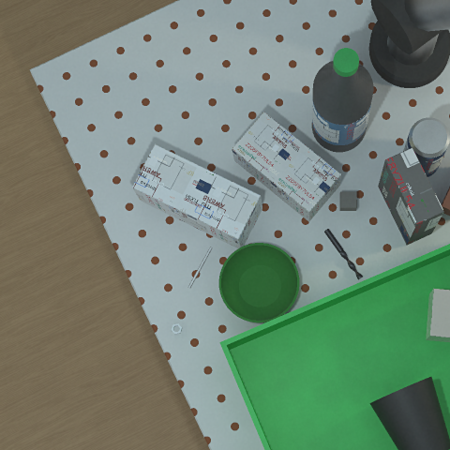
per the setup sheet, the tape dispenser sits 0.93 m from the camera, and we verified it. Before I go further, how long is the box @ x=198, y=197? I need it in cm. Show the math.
Distance ≈ 174.3 cm
Edge pixels: (141, 169), (254, 224)
Size in pixels = √((254 − 141)² + (224 − 169)²) = 126 px
Focal length ≈ 1320 px
Physical size = distance × size in pixels ÷ focal length = 174.3 × 126 ÷ 1320 = 16.6 cm
